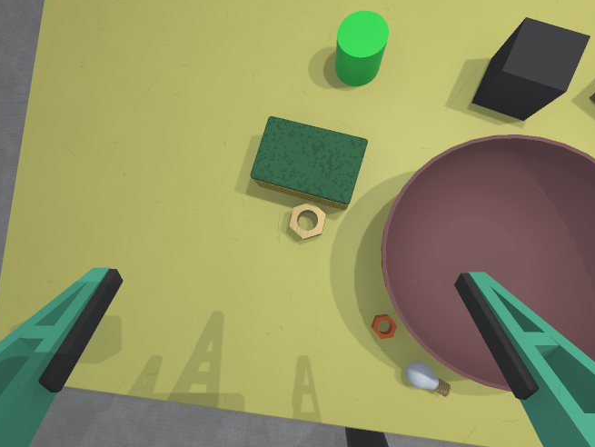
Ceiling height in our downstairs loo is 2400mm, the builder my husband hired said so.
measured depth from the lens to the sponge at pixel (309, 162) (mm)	268
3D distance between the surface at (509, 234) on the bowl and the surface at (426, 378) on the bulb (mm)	150
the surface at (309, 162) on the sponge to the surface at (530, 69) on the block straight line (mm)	193
